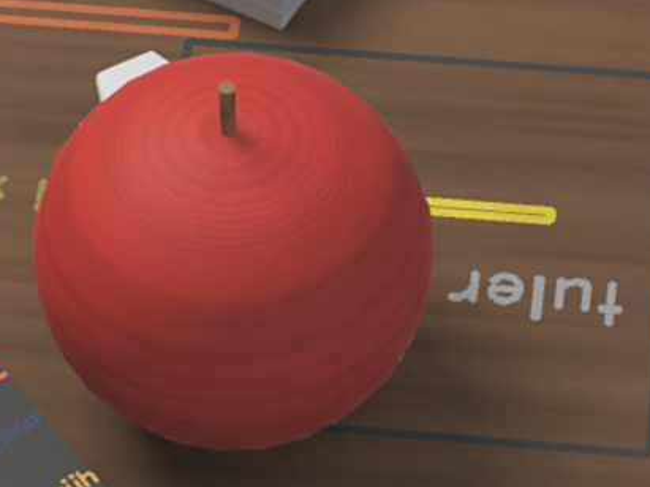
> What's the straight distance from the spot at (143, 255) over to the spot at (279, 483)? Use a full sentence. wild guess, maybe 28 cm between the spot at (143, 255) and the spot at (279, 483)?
As the crow flies, the spot at (143, 255) to the spot at (279, 483) is 5.5 cm.
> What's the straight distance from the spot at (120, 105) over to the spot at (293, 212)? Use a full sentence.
From the spot at (120, 105) to the spot at (293, 212) it is 3.6 cm.
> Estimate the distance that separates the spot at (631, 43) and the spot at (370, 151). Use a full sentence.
Taking depth into account, the spot at (631, 43) and the spot at (370, 151) are 9.5 cm apart.
